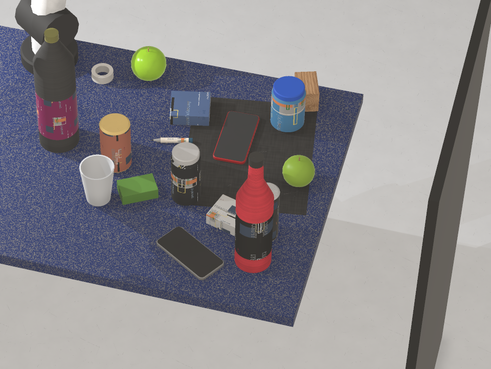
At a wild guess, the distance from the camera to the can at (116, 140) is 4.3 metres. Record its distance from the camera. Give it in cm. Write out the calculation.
Actual size ≈ 13.2 cm
Edges: (114, 113), (117, 172)
Apparent size = √((117 - 114)² + (172 - 113)²) = 59 px
Focal length ≈ 1820 px
Distance = focal length · actual size / apparent size = 1820 · 13.2 / 59 = 407.2 cm
